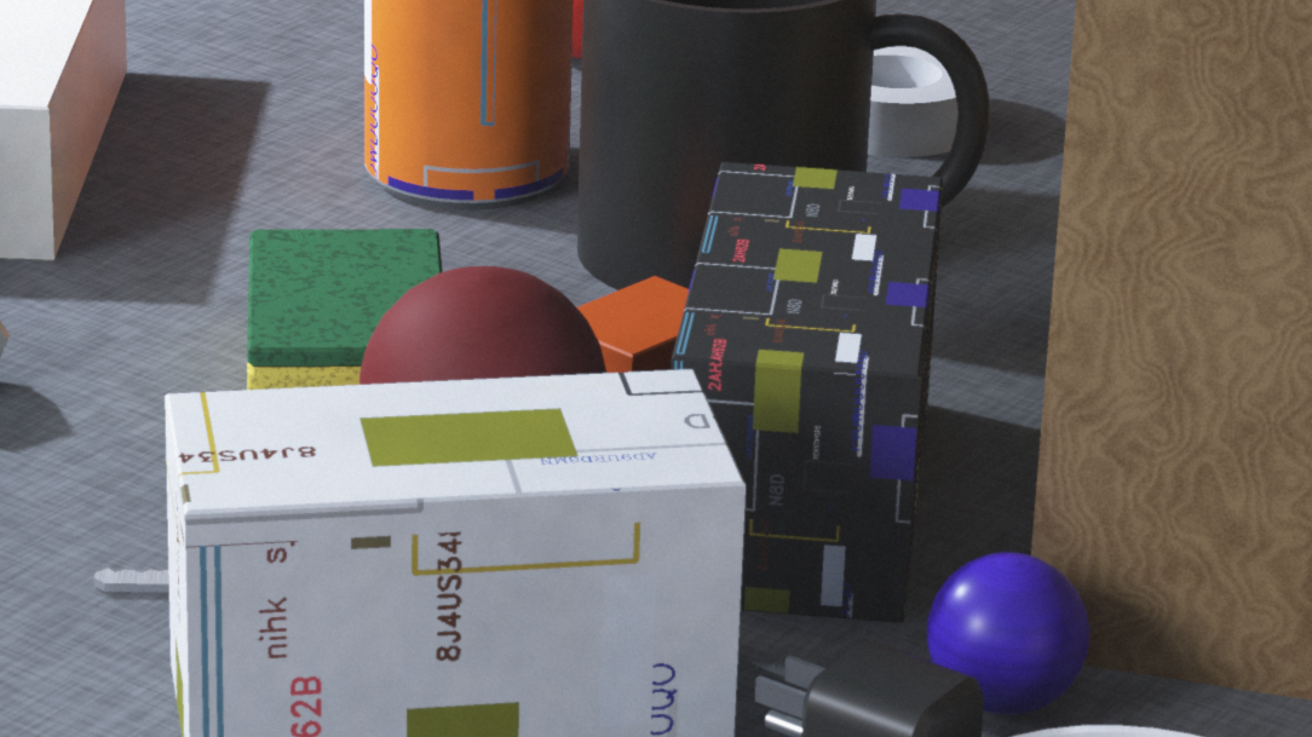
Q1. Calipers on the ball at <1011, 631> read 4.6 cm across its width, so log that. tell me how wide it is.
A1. You said it's 4.6 cm.

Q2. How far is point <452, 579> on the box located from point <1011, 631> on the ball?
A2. It comes to 16.3 cm.

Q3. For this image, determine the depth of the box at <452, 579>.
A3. 109.6 cm.

